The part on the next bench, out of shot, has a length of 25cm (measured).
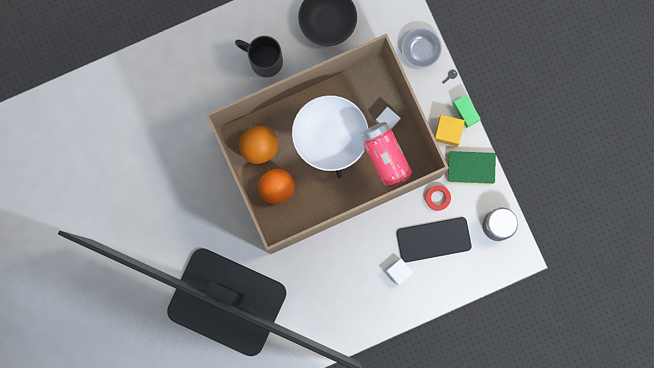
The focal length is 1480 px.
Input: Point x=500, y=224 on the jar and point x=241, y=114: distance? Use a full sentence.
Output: In the real scene, point x=500, y=224 on the jar and point x=241, y=114 are separated by 59cm, point to point.
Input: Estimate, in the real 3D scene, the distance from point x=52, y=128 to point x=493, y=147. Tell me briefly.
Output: Measured in 3D, the distance from point x=52, y=128 to point x=493, y=147 is 133cm.
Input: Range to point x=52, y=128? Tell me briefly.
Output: The camera is separated from point x=52, y=128 by 319cm.
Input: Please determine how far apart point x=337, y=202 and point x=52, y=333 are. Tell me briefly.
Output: The Euclidean distance from point x=337, y=202 to point x=52, y=333 measures 67cm.
